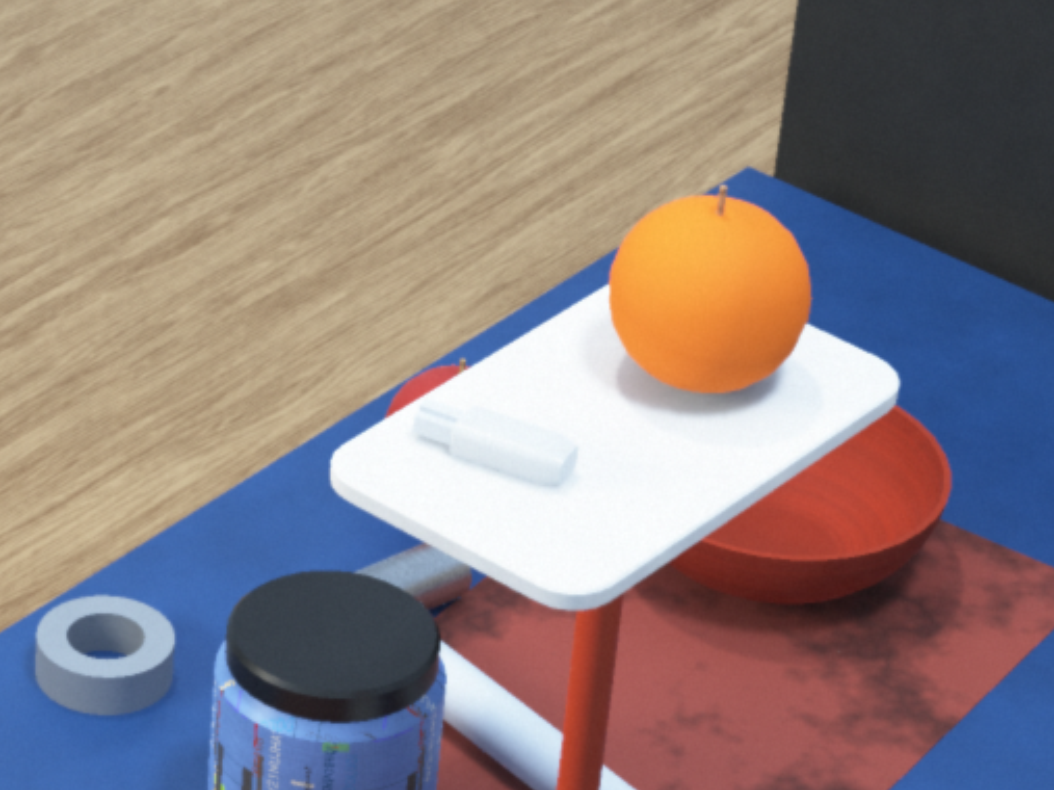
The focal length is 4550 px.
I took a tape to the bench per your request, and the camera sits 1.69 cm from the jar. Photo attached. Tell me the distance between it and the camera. It looks closer to 1.69 m, so I'd double-check that 1.69 cm.
